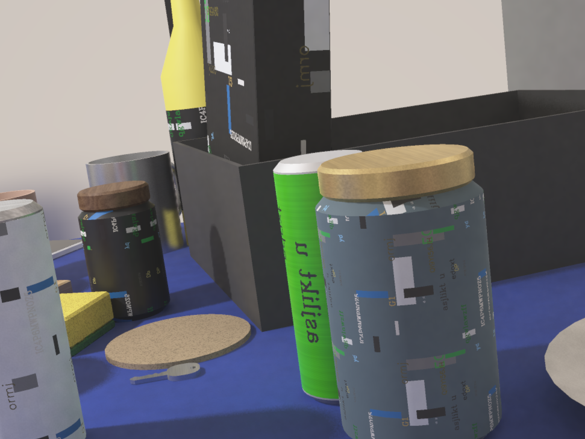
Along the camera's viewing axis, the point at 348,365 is 40 centimeters out.
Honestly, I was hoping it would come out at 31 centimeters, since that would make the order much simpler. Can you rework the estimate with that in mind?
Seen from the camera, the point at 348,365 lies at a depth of 40 centimeters.
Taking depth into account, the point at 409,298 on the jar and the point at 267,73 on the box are 32 centimeters apart.
